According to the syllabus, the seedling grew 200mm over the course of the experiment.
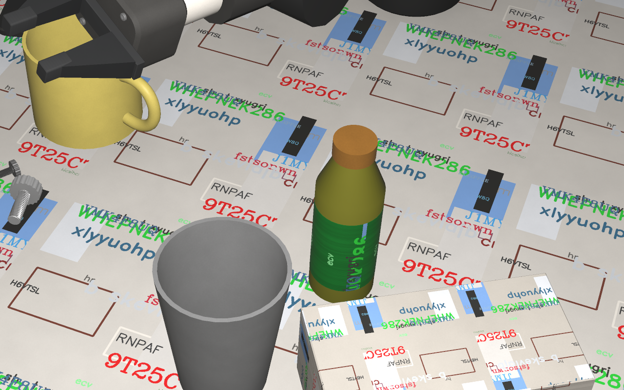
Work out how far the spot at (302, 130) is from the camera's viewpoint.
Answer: Somewhere near 998mm.
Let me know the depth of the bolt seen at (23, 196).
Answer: I'd say 906mm.
